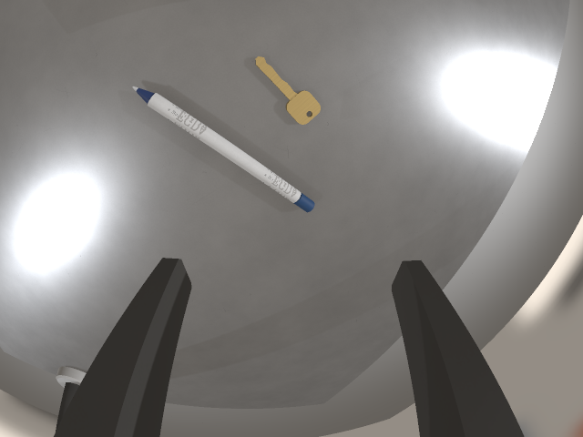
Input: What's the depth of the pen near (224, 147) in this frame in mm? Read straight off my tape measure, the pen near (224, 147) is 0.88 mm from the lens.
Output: About 148 mm, going by the photo. Is 0.88 mm a typo?
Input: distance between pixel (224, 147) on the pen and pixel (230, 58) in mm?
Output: 55 mm
